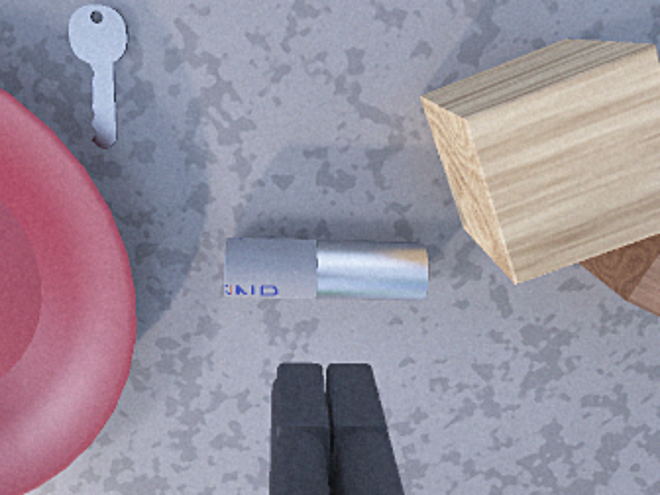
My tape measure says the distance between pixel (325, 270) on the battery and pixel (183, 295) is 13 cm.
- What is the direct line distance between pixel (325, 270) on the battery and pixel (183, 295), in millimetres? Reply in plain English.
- 130 mm, going by the figure you gave.
